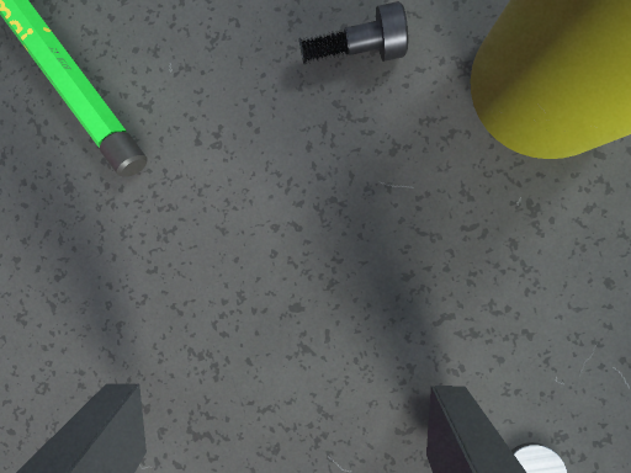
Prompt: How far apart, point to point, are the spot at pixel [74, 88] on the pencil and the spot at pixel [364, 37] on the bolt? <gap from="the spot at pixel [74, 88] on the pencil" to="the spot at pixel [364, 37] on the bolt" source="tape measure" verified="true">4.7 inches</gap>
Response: 4.7 inches

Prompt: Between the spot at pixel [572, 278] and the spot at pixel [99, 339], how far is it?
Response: 7.9 inches

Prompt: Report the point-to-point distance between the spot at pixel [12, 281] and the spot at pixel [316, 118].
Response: 6.1 inches

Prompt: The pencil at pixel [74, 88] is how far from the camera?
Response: 6.3 inches

